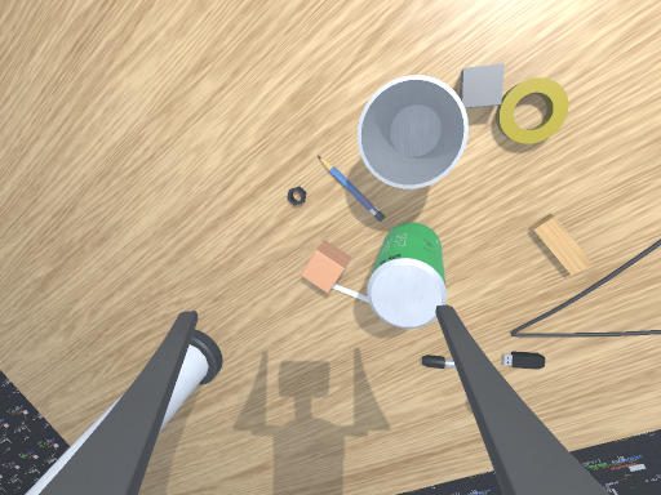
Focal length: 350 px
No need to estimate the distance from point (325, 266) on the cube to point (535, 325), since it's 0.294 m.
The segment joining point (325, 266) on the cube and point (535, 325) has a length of 0.294 m.
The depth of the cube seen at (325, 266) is 0.473 m.
